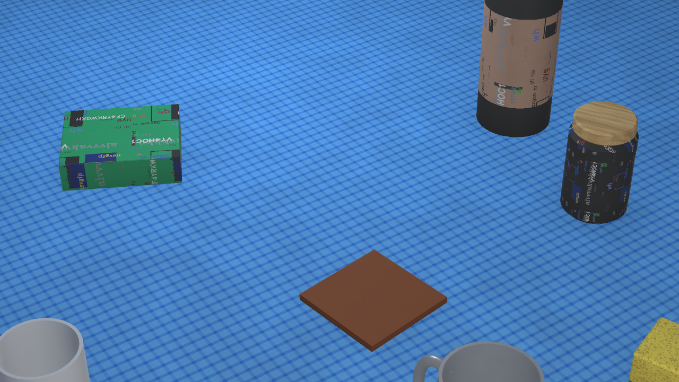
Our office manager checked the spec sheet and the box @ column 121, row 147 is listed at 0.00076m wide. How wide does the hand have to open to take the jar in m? 0.07m.
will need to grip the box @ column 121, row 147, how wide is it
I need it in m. It looks closer to 0.13m, so I'd double-check that 0.00076m.
